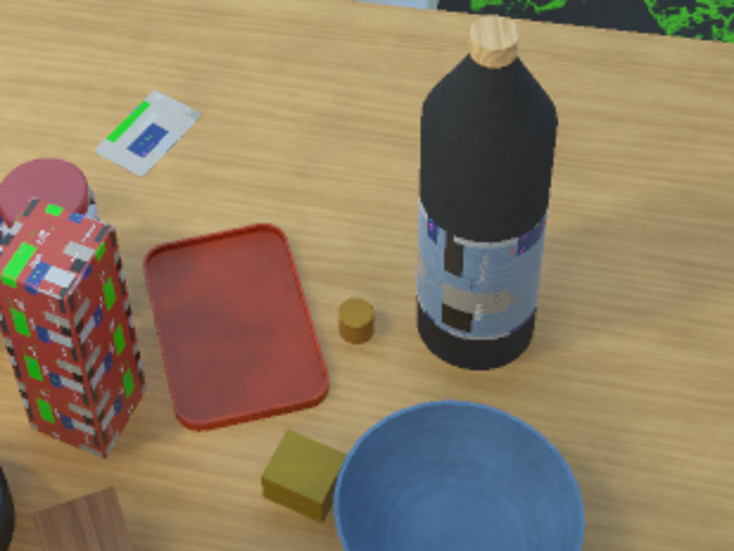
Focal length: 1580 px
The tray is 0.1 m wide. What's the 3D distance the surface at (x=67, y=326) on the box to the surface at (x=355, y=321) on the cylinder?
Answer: around 0.218 m
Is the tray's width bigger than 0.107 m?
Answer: no
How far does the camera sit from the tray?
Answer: around 1.034 m
